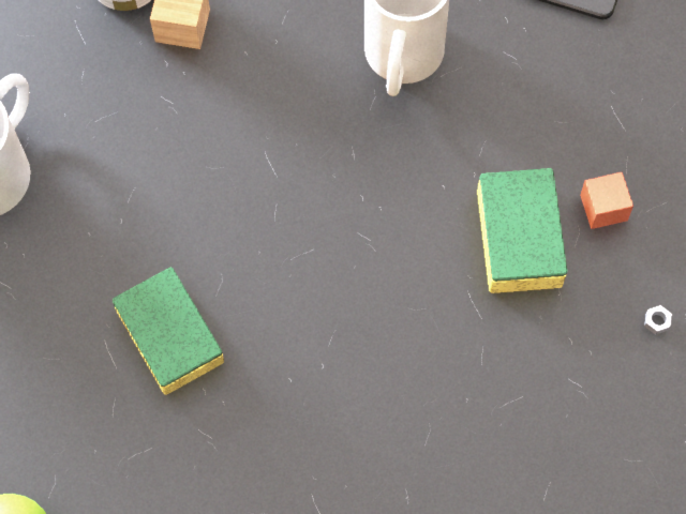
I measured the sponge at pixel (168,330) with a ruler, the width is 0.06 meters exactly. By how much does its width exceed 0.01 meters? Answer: 0.05 meters
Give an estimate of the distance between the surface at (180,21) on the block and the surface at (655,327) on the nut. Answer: 0.5 meters
